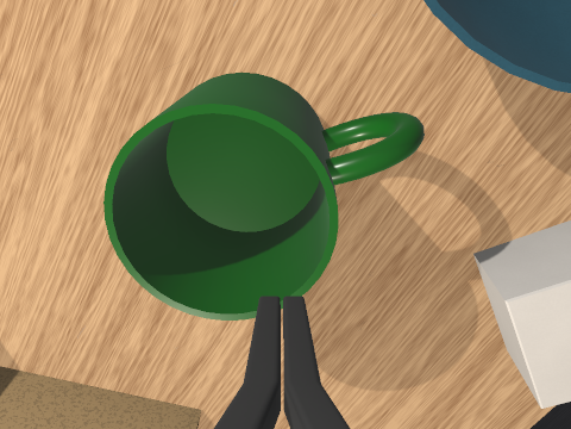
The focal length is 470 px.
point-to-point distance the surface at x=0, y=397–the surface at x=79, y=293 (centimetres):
8
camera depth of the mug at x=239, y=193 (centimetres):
23.6
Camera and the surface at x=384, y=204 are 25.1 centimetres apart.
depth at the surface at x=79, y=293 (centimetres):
28.2
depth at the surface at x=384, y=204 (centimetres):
25.1
